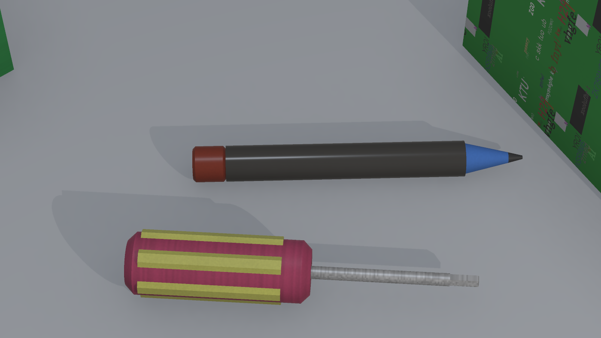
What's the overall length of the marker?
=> 12.1 cm.
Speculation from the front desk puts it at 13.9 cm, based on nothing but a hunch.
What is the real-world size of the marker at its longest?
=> 12.1 cm.
